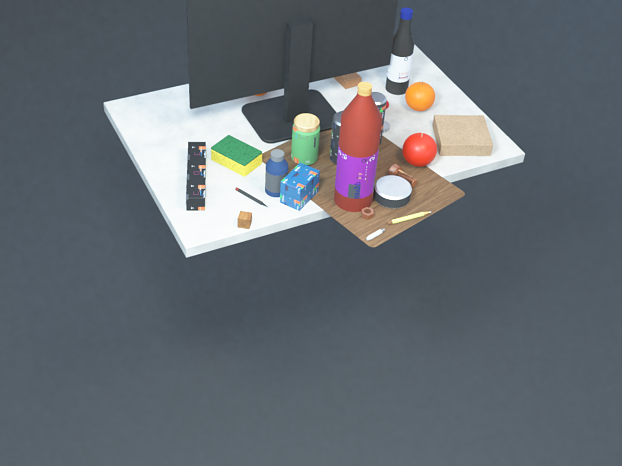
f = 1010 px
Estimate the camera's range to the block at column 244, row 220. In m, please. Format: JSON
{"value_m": 2.2}
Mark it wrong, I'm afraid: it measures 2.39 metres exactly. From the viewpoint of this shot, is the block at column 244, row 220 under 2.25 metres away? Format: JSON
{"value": false}
